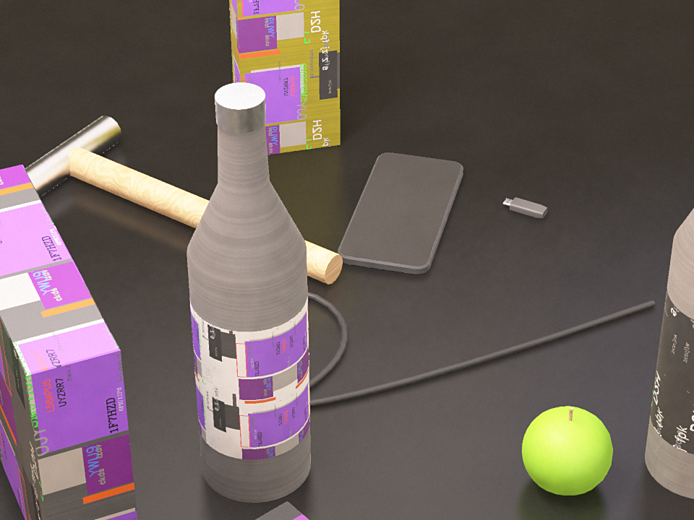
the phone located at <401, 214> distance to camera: 1.49 meters
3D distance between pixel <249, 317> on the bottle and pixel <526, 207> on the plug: 0.42 meters
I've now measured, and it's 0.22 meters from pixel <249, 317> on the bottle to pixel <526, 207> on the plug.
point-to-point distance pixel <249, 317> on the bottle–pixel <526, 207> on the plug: 0.22 meters
